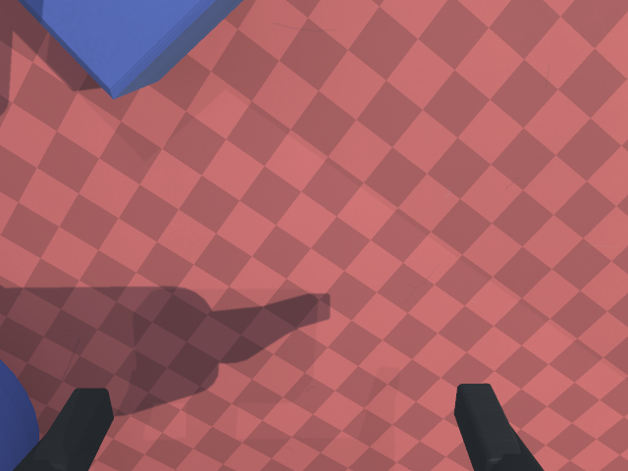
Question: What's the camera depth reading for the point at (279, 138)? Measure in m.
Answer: 0.127

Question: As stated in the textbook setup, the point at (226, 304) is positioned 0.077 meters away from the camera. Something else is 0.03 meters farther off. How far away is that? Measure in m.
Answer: 0.107

